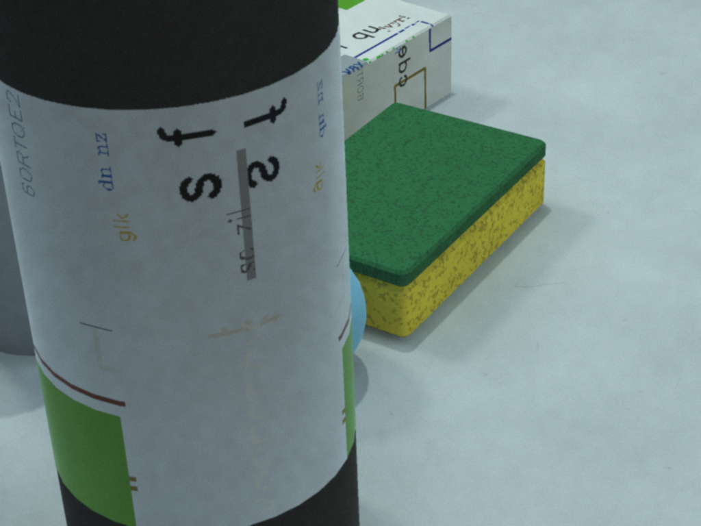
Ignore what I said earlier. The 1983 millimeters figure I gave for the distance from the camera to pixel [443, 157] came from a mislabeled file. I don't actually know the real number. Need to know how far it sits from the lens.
527 millimeters.
